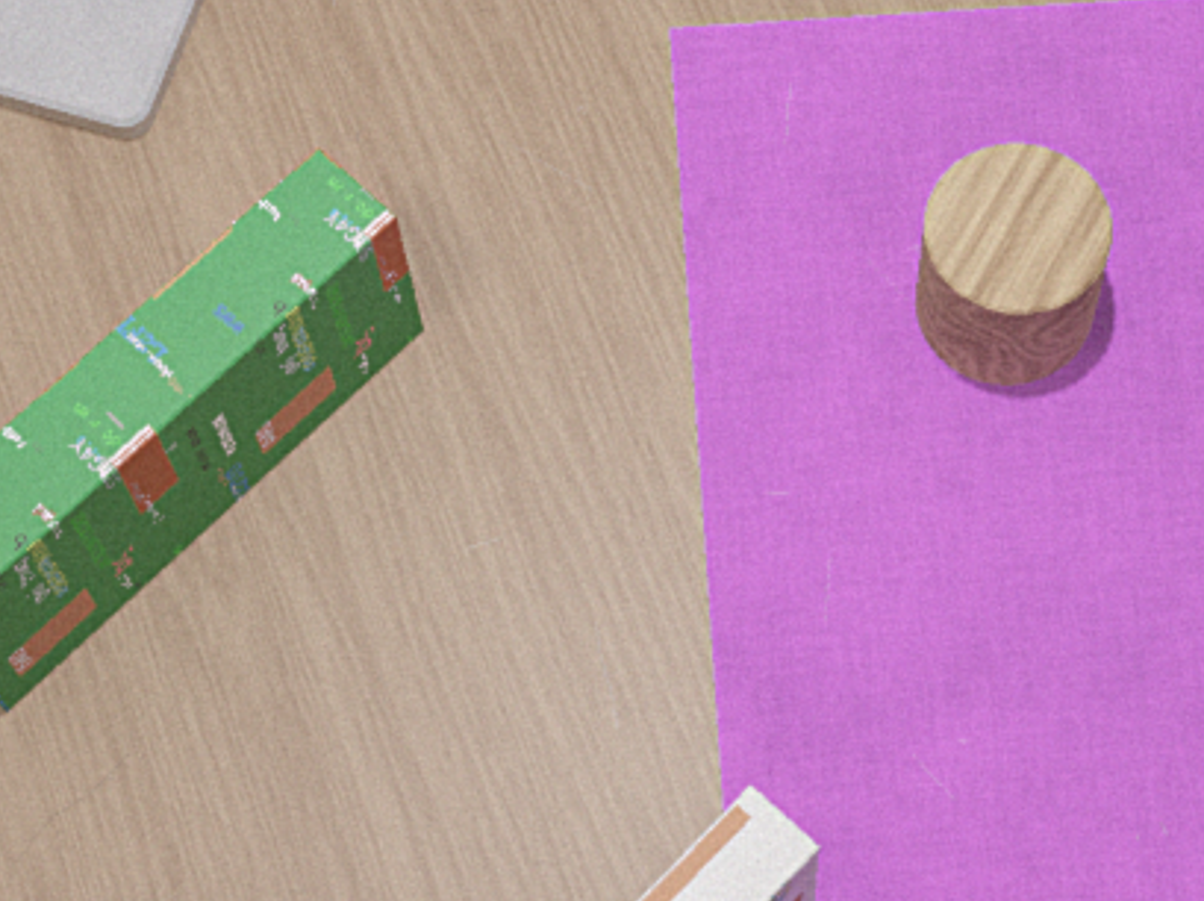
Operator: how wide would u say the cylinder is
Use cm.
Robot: 5.5 cm
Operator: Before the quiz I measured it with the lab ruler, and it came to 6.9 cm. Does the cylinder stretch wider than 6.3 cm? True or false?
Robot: True
